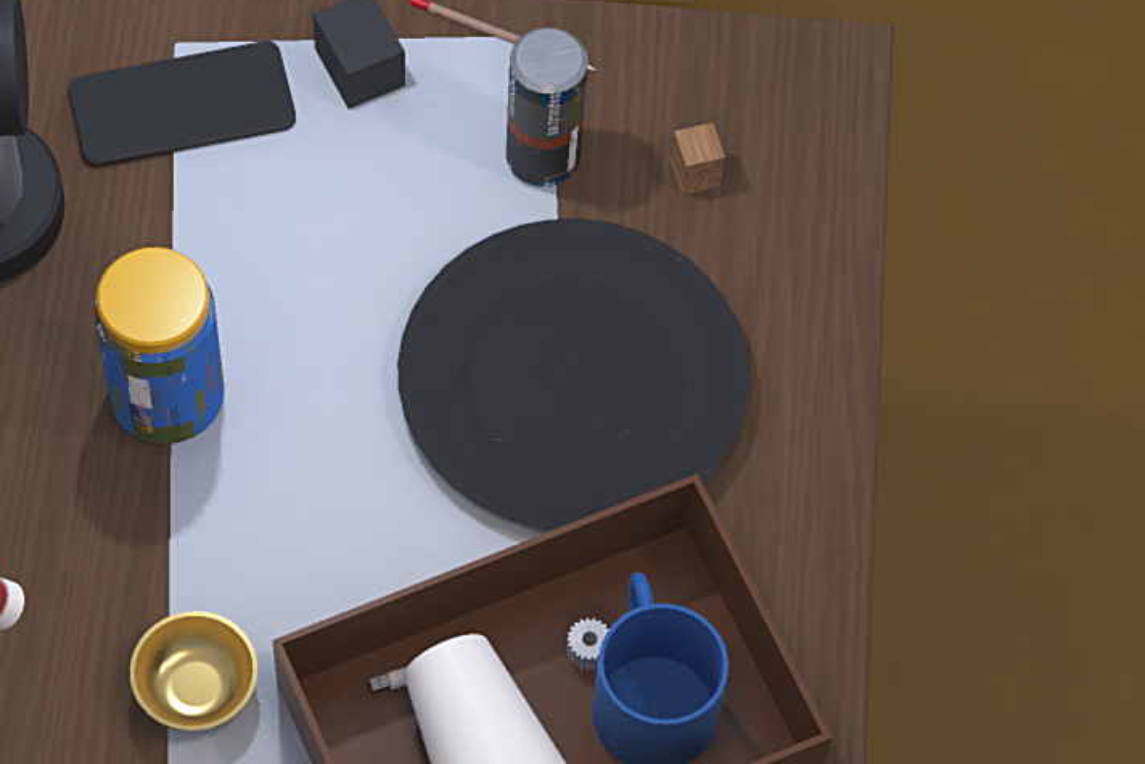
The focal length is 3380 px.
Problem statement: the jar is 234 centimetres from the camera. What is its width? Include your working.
Depth ≈ 234.0 cm (given)
Edge pixels: (102, 352), (217, 338)
Span in pixels = √((217 − 102)² + (352 − 338)²) = 116 px
Actual span = depth × span in pixels ÷ focal length = 234.0 × 116 ÷ 3380 = 8.0 cm
